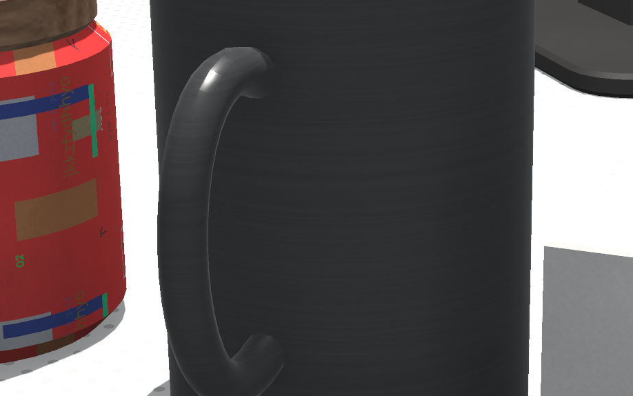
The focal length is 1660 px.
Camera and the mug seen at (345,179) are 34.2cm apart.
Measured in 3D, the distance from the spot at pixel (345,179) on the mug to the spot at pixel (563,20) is 42.9cm.
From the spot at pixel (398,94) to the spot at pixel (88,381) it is 12.6cm.
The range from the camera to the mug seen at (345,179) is 34.2cm.
